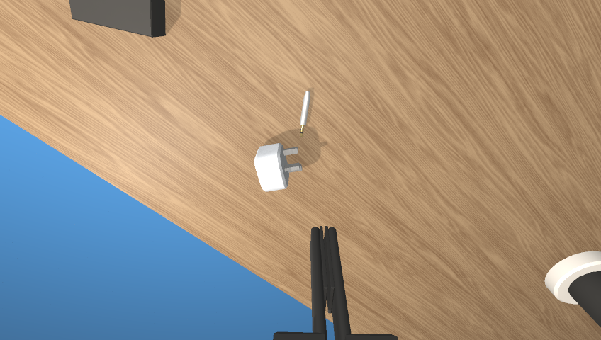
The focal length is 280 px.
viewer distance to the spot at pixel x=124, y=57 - 27 centimetres.
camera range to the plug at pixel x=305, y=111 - 28.7 centimetres.
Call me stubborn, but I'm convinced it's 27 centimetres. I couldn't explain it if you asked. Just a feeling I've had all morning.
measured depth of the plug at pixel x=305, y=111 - 28.7 centimetres.
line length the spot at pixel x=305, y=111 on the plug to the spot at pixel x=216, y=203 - 16.8 centimetres.
